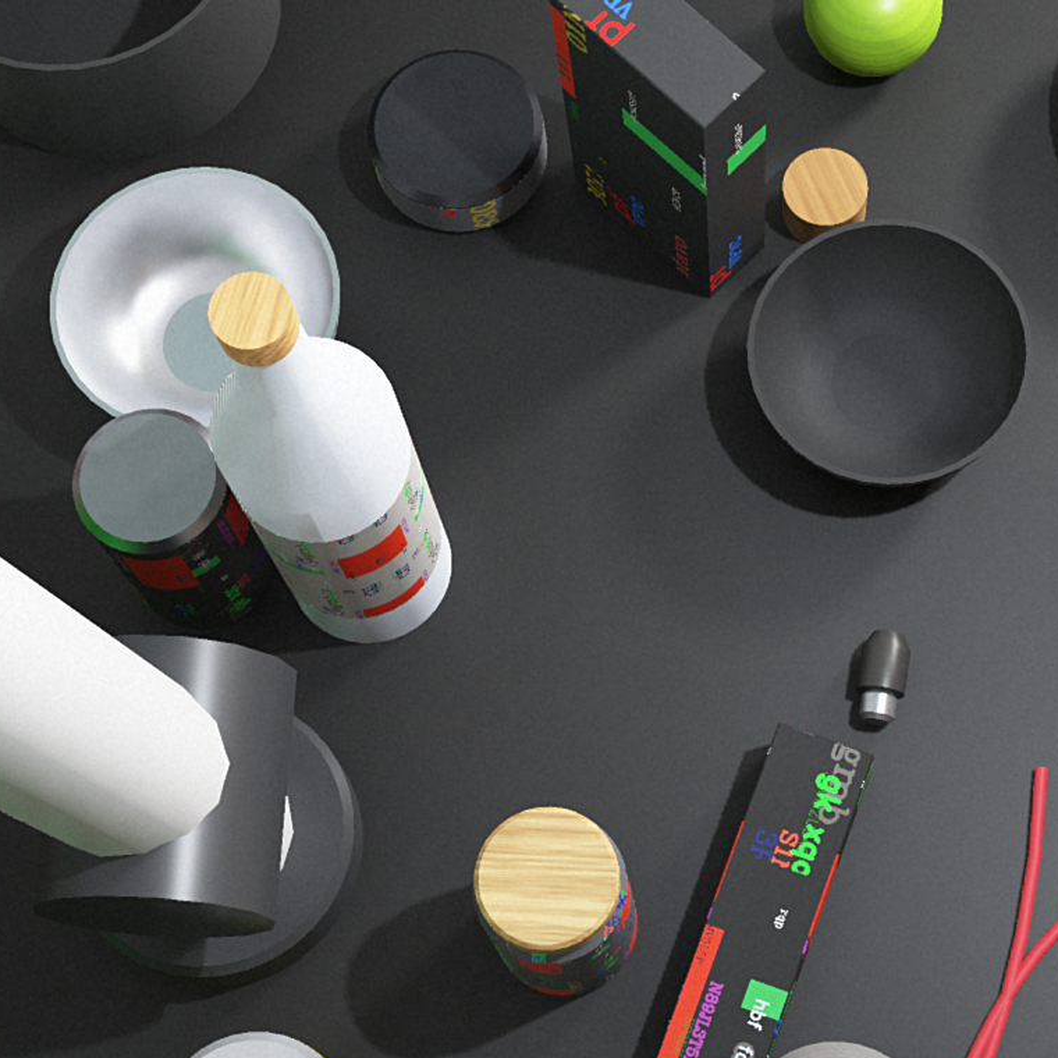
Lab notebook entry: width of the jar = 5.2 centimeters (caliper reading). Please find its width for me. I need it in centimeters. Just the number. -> 5.2
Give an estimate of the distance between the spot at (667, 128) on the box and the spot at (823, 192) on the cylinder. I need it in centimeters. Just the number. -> 12.1
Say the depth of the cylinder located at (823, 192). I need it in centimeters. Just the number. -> 104.7
